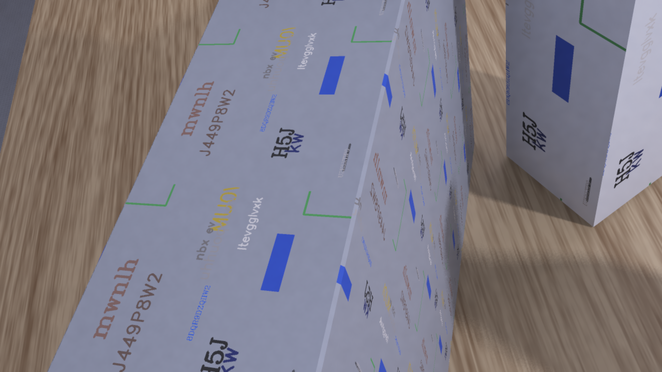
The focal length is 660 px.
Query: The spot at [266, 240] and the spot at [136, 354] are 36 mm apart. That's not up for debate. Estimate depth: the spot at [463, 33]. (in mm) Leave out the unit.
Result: 334
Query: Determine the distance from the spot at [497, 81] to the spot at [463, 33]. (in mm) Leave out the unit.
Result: 126
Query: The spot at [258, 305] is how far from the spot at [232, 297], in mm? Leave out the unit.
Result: 6
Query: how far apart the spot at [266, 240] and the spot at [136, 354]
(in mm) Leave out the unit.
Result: 36
